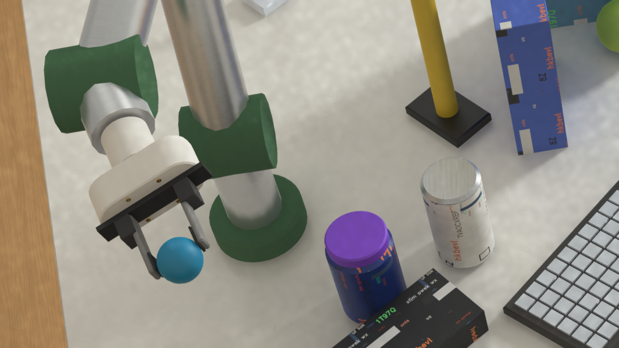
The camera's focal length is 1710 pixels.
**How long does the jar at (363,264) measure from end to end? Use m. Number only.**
0.11

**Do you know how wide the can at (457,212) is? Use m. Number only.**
0.06

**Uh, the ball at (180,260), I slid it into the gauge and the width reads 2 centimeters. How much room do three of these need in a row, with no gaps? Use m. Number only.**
0.06

